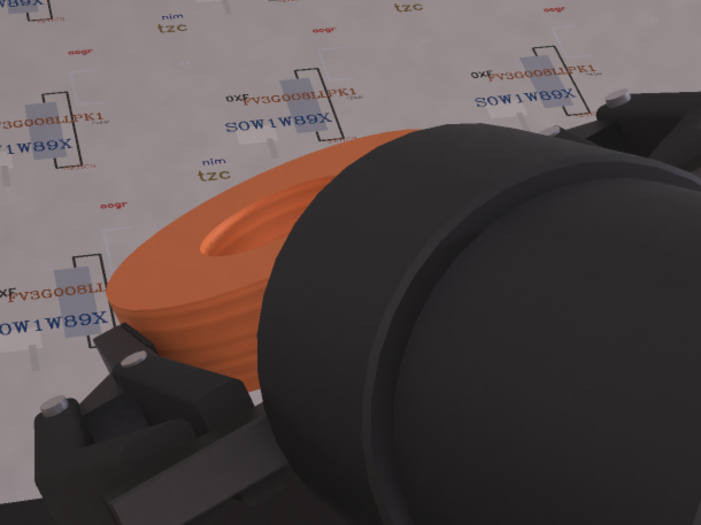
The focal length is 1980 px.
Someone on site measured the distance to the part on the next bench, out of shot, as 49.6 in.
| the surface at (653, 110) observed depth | 13.4 in |
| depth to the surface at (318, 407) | 10.6 in |
